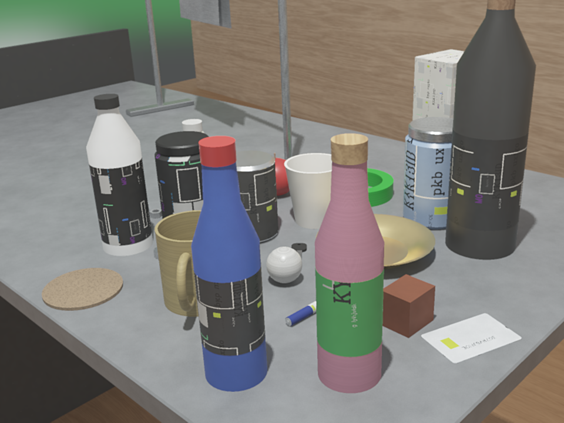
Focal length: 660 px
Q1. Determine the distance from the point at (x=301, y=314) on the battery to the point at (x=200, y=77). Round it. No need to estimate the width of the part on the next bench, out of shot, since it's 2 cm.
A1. 537 cm.

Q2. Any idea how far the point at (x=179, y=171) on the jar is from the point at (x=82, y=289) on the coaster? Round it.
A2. 21 cm.

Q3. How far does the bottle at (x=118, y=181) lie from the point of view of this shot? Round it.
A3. 83 cm.

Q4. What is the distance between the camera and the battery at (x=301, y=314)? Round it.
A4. 71 cm.

